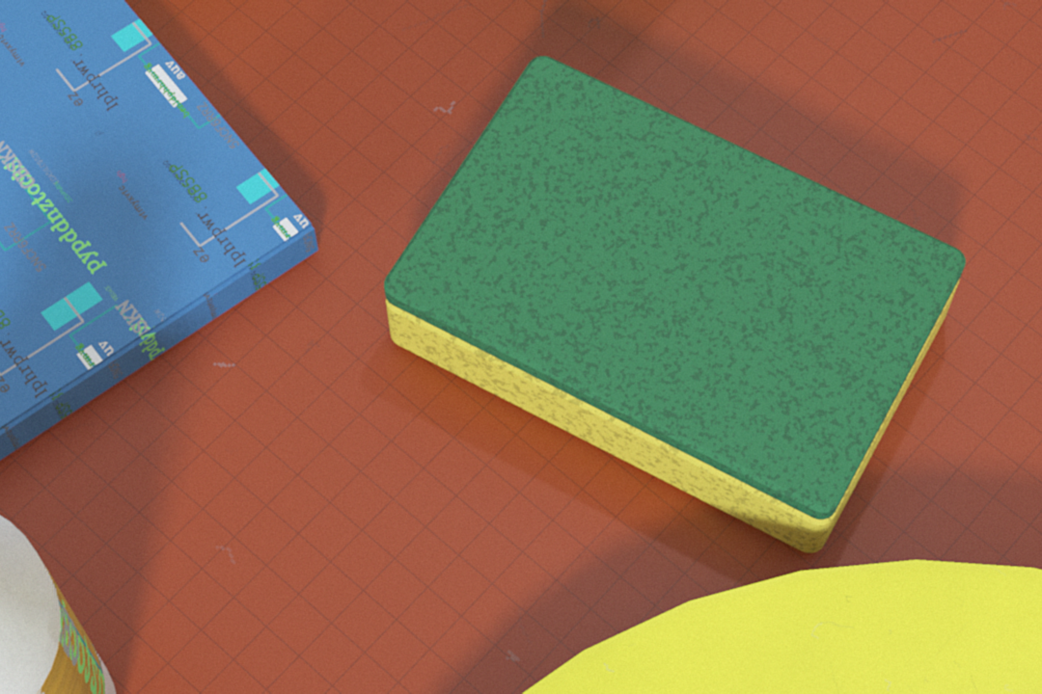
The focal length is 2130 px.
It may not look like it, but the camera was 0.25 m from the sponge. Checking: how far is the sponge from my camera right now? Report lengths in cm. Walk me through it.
Distance = 25.0 cm (given)
No estimate is needed, so the answer is 25.0 cm.
